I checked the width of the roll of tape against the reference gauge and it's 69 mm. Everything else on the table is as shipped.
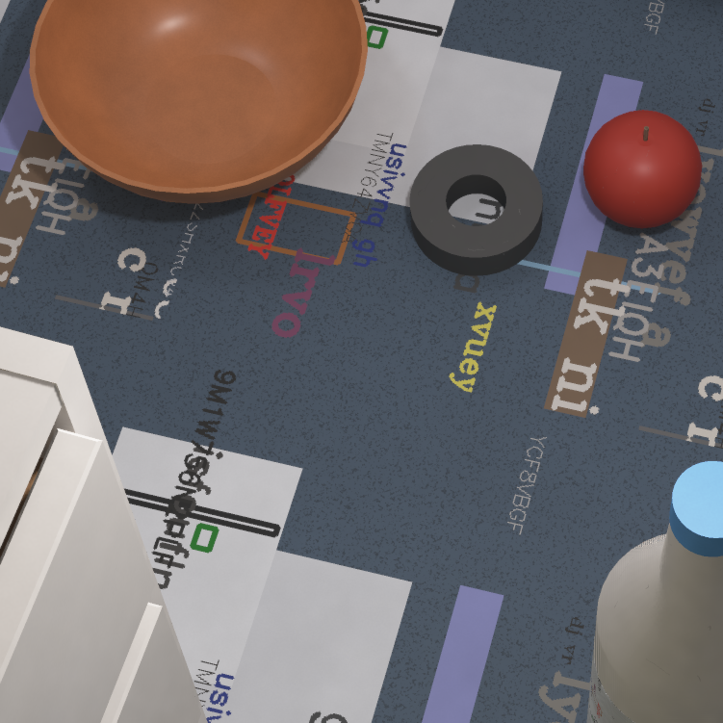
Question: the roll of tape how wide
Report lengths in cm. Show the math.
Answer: Real span = 6.9 cm (your figure)
Answer: 6.9 cm
